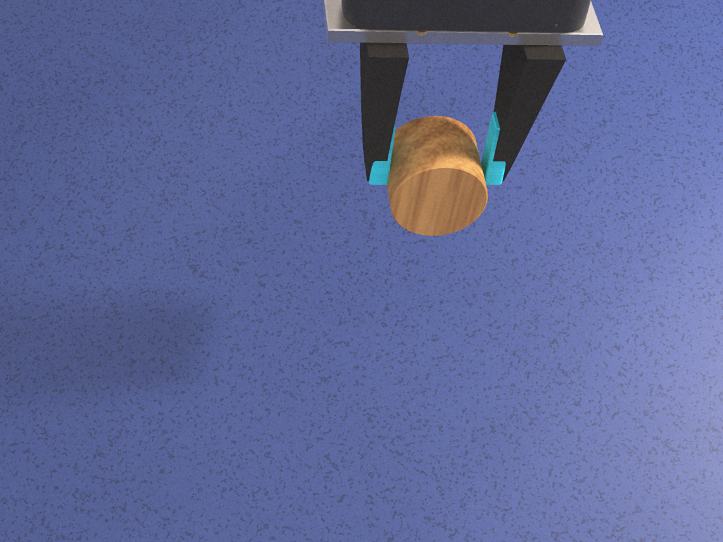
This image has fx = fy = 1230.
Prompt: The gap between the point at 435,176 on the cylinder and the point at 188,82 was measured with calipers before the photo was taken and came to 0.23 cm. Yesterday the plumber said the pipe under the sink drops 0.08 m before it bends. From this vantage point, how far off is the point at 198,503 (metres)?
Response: I'd say 0.56 m.

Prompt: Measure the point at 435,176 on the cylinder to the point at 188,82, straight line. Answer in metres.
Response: It looks closer to 0.23 m, so I'd double-check that 0.23 cm.

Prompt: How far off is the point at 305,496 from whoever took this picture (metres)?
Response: Looks like 0.56 m.

